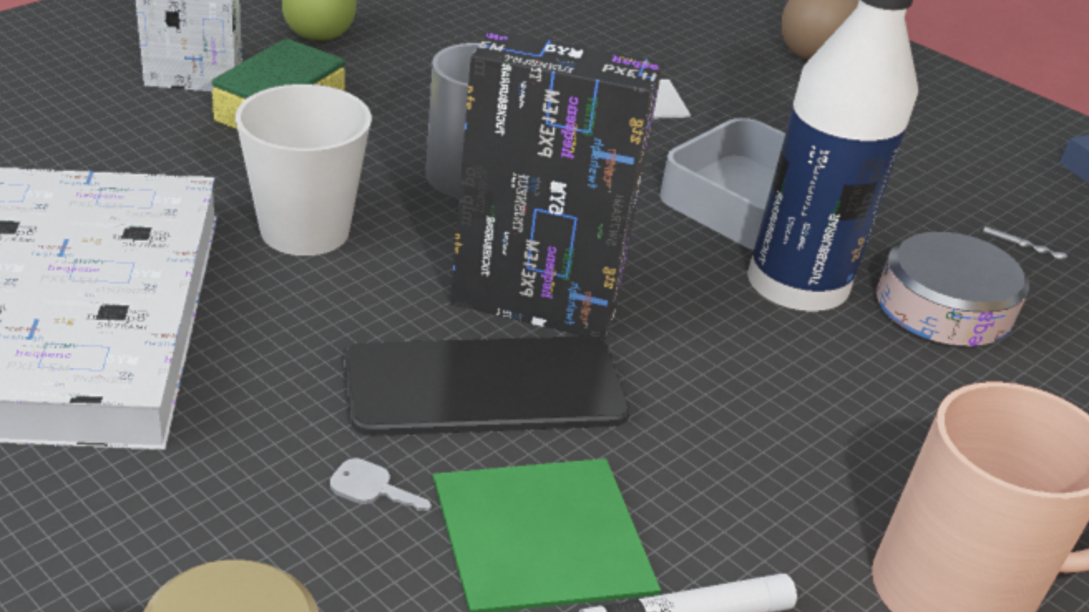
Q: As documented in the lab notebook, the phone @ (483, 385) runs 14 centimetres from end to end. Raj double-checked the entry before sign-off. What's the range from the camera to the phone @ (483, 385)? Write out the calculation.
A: Physical span ≈ 14.0 cm (your figure)
Edge pixels: (347, 390), (619, 379)
Span in the image = √((619 − 347)² + (390 − 379)²) = 272 px
Focal length ≈ 1300 px
Distance from the camera = focal length × physical span / span in the image = 1300 × 14.0 / 272 = 66.9 cm
